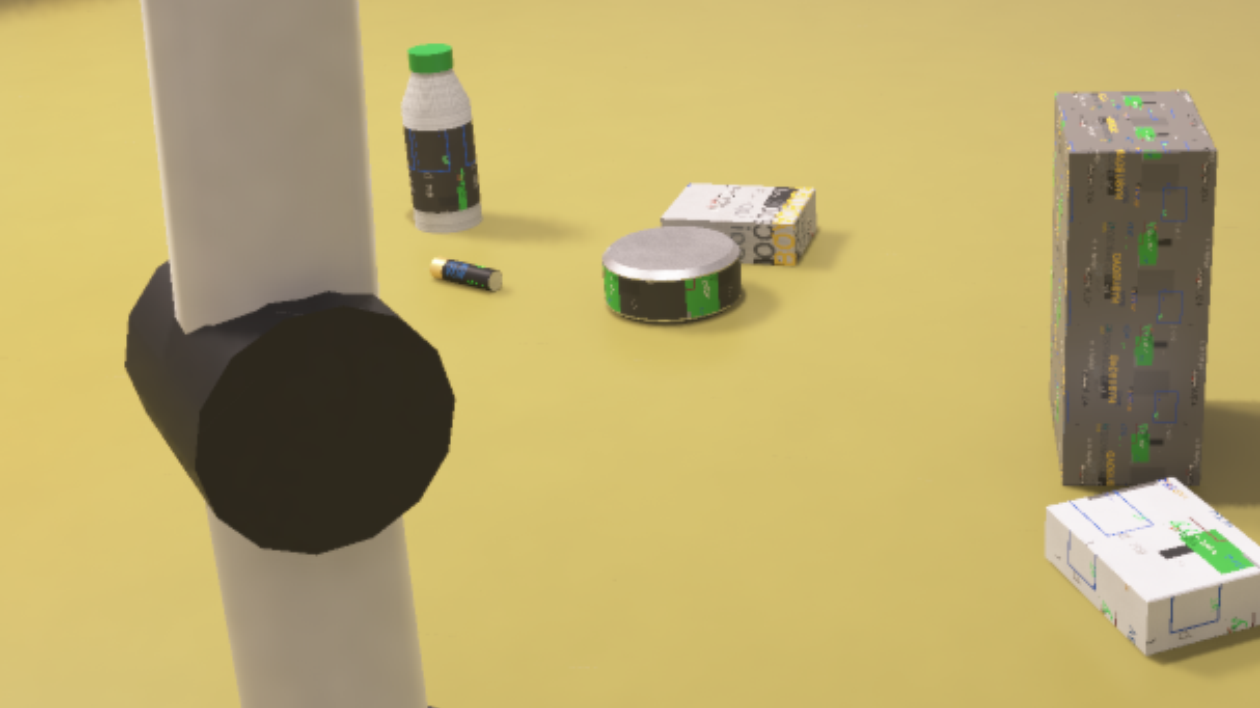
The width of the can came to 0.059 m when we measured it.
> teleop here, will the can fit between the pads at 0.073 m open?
yes
